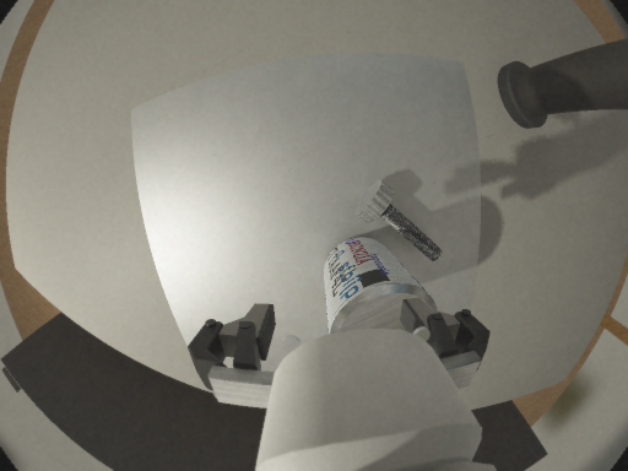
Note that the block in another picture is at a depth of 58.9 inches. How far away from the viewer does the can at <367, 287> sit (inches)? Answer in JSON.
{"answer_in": 5.2}

